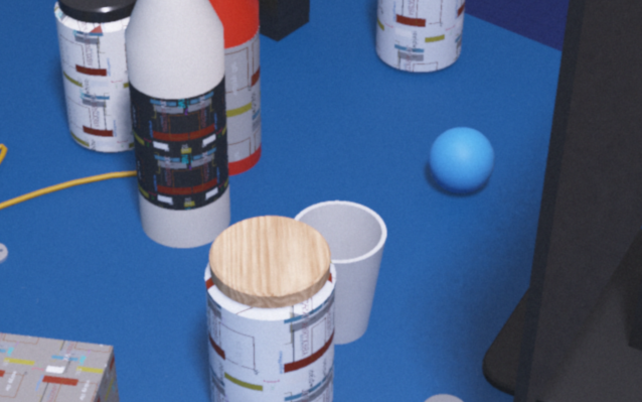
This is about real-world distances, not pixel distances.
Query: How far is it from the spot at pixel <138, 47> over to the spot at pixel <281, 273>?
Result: Roughly 9.4 in.
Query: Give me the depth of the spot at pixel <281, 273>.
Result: Roughly 39.1 in.
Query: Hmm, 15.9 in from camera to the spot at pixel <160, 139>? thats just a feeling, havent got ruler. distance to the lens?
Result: Roughly 46.2 in.
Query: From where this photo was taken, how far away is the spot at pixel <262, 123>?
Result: Roughly 54.2 in.
